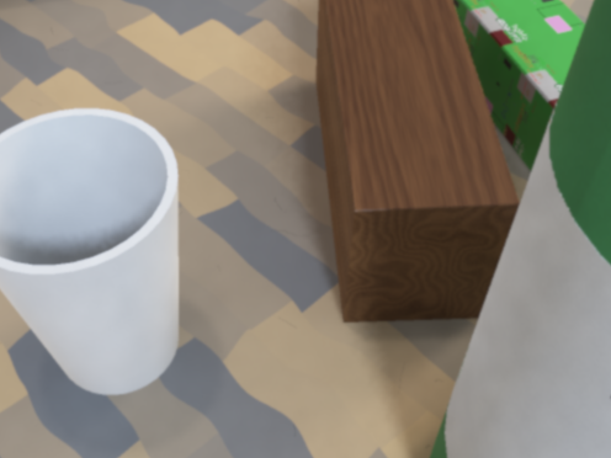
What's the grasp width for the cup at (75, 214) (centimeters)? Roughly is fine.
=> Approx. 6 centimeters.
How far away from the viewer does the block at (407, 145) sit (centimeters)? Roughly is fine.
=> Approx. 26 centimeters.
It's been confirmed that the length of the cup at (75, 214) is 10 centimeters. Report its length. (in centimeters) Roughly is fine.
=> 10 centimeters.
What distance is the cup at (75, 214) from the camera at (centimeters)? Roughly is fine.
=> Approx. 29 centimeters.
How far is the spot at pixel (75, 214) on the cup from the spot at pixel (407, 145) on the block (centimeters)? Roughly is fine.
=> Approx. 13 centimeters.
